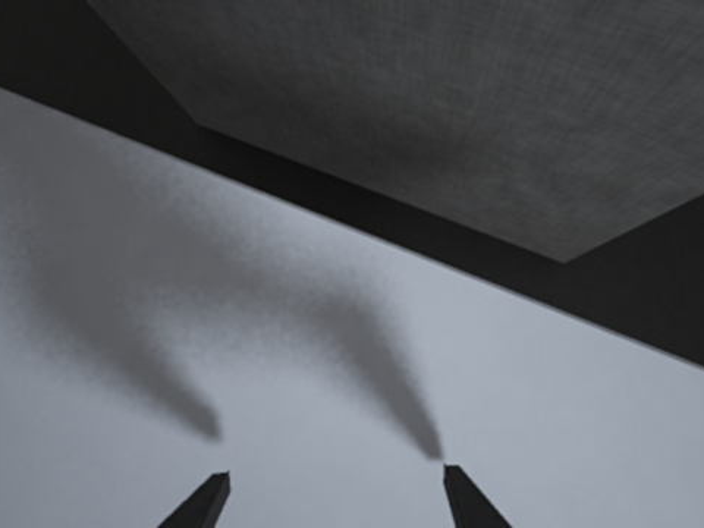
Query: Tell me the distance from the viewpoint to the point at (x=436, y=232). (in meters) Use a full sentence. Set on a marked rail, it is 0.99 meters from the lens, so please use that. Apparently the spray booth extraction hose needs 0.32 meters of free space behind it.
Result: The distance between the lens and the point at (x=436, y=232) is 0.99 meters.
